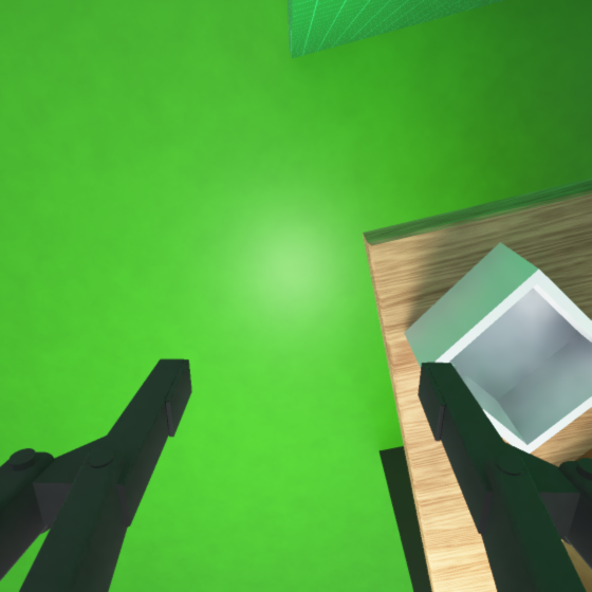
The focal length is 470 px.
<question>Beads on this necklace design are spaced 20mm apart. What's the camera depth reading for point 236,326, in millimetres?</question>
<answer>1167mm.</answer>
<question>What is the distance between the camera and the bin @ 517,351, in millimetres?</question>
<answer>342mm.</answer>
